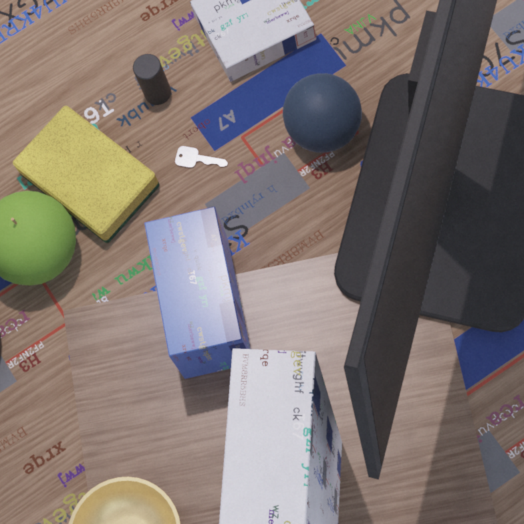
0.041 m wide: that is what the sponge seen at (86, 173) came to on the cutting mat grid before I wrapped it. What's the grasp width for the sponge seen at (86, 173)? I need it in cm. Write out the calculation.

Actual size = 4.1 cm (given)
There's nothing to calculate: the width is 4.1 cm.
